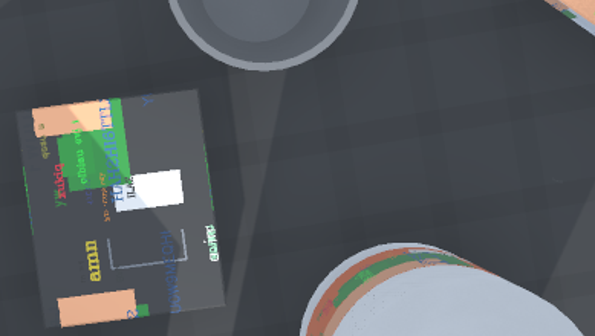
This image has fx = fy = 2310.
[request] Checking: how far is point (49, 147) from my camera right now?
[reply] 930 mm
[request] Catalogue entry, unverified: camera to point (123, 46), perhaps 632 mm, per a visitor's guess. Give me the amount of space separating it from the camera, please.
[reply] 961 mm
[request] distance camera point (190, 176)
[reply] 933 mm
